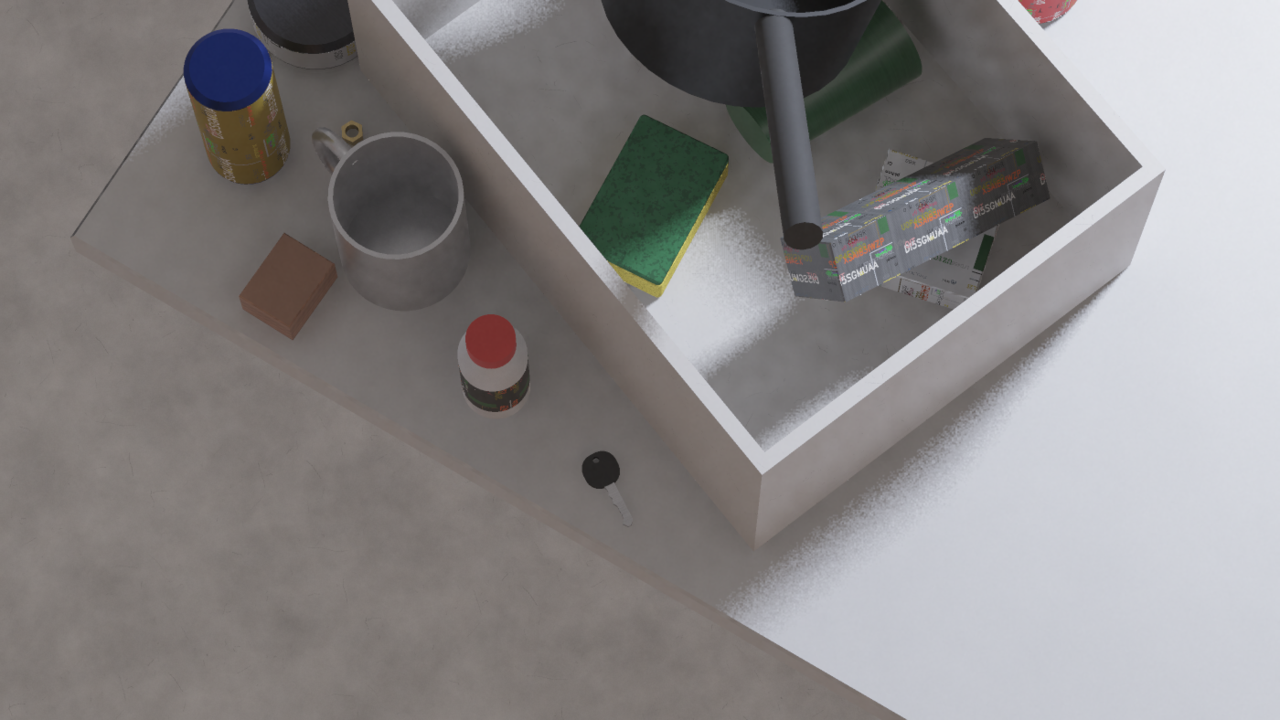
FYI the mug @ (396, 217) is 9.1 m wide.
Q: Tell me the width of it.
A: 9.1 m can't be right. It looks like about 0.08 m.
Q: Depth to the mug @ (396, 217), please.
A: 2.39 m.
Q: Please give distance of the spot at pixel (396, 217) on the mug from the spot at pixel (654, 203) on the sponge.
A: 0.16 m.
